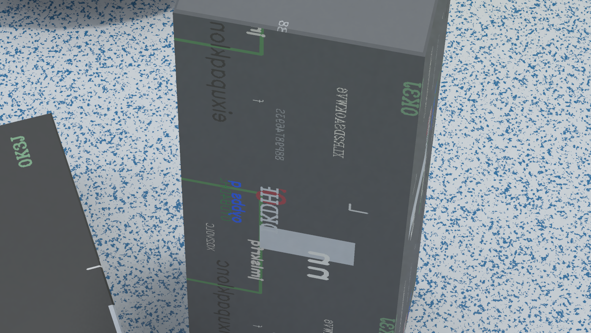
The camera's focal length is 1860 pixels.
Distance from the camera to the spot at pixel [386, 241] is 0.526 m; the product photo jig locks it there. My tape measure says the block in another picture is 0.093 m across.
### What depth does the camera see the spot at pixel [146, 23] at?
0.719 m

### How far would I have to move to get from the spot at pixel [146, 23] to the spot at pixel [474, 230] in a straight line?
0.154 m

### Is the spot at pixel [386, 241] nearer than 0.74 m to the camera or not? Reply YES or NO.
YES

